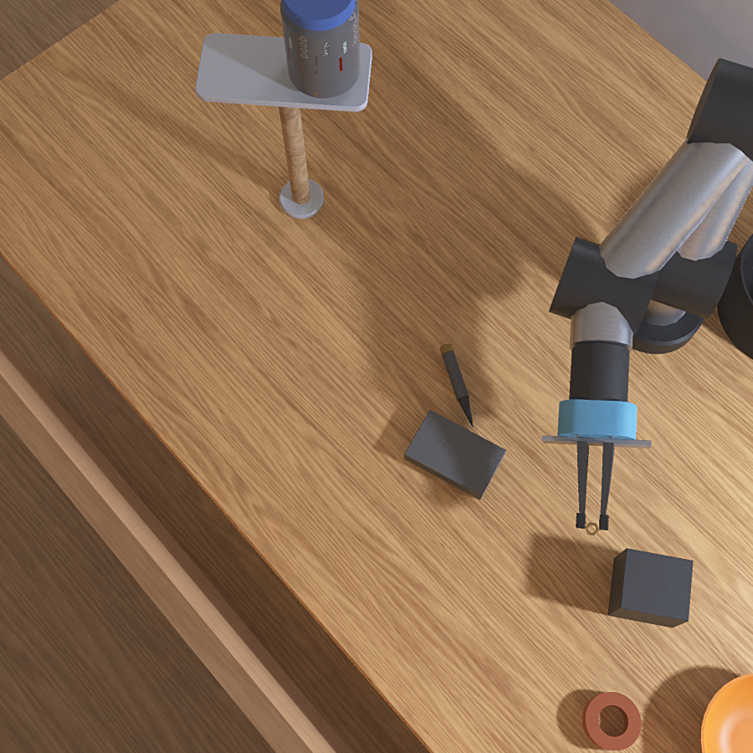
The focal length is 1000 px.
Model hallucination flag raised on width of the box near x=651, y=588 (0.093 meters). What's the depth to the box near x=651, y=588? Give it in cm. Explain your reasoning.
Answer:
Physical size: about 8.2 cm
Endpoints: (612, 581), (690, 595)
Size in pixels = sqrt((690 - 612)^2 + (595 - 581)^2) = 79 px
Distance = focal length * physical size / size in pixels = 1000 * 8.2 / 79 = 103.8 cm
